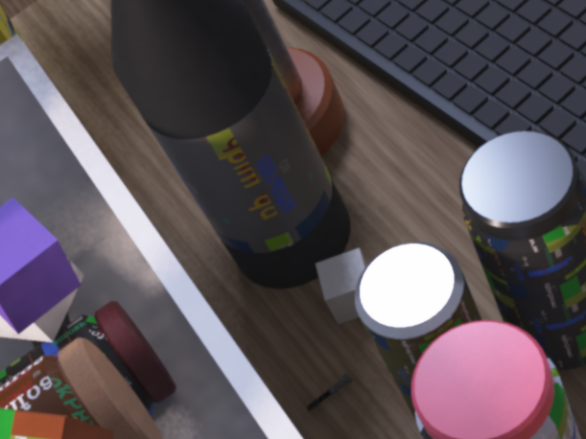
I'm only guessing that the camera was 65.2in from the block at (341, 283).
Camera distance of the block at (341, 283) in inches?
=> 31.6
